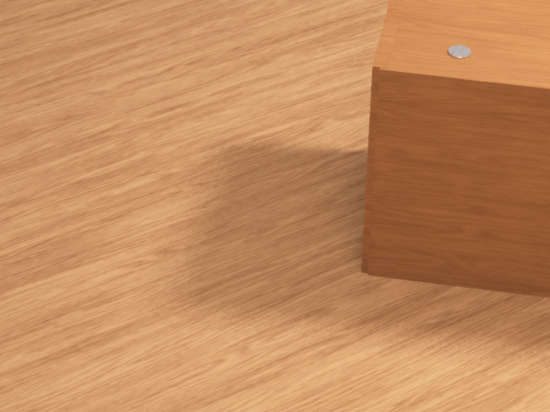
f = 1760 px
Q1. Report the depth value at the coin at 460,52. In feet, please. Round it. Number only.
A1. 6

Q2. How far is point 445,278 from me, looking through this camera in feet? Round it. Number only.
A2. 7

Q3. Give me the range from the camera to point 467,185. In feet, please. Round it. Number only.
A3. 7

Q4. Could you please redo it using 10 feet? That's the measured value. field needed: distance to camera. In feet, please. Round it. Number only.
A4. 10

